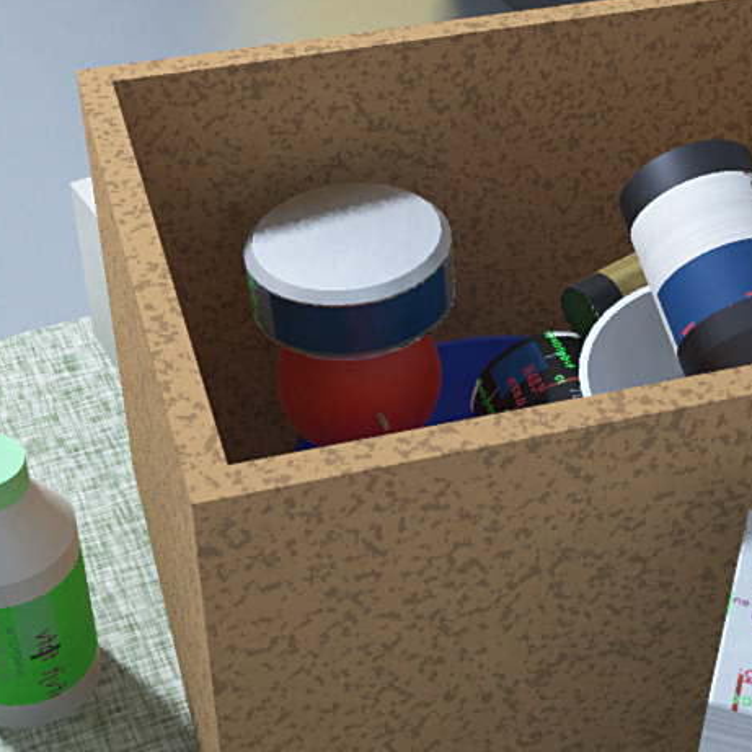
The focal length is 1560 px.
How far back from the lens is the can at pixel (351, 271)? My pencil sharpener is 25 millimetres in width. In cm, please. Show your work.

Real span ≈ 8.1 cm
Edges: (250, 286), (452, 257)
Apparent span = √((452 - 250)² + (286 - 257)²) = 204 px
Distance from the camera = focal length × real span / apparent span = 1560 × 8.1 / 204 = 61.9 cm
